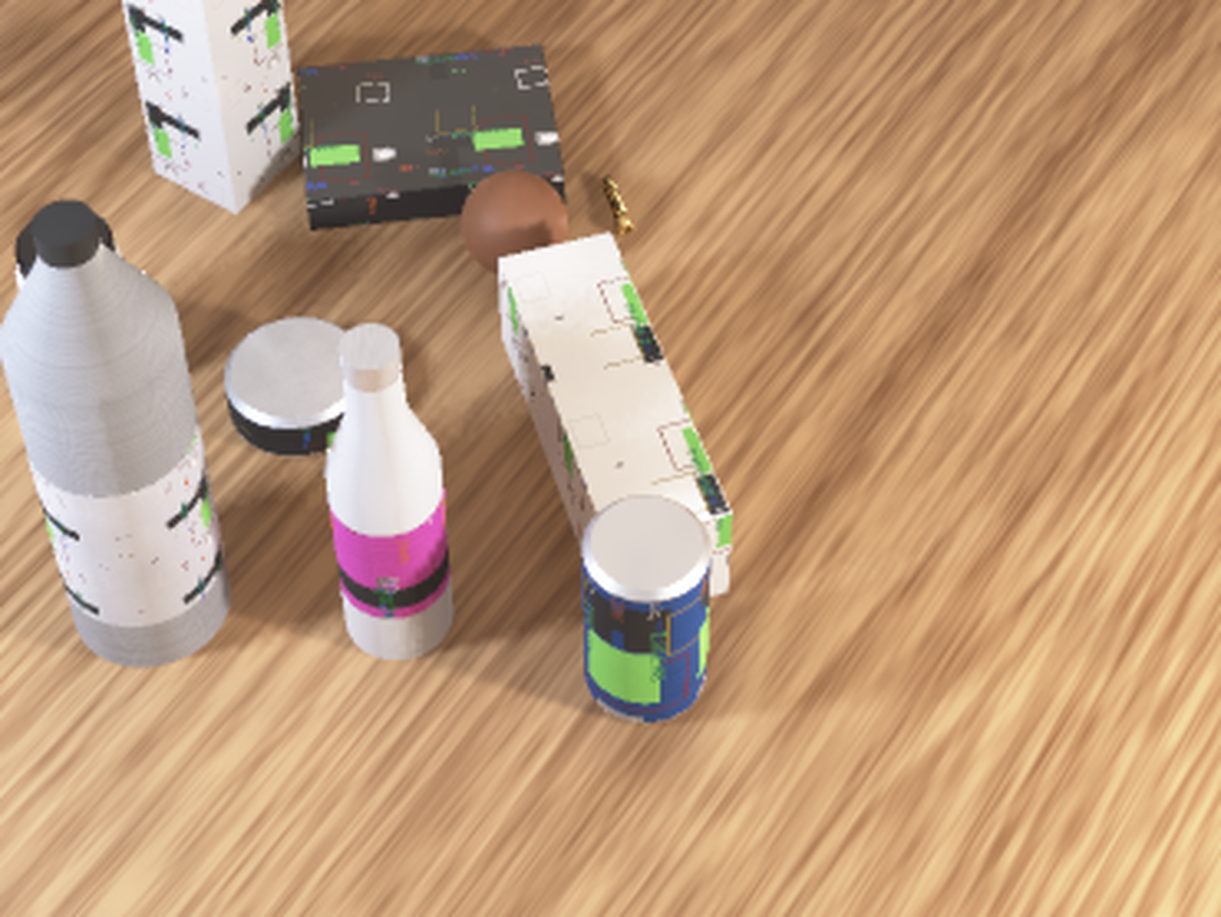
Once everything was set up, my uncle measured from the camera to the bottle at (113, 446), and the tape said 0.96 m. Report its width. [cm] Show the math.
Depth = 96.0 cm (from the question)
Edge pixels: (26, 449), (195, 416)
Span in pixels = sqrt((195 - 26)^2 + (449 - 416)^2) = 172 px
Focal length: about 2470 px
Physical span = depth * span in pixels / focal length = 96.0 * 172 / 2470 = 6.7 cm
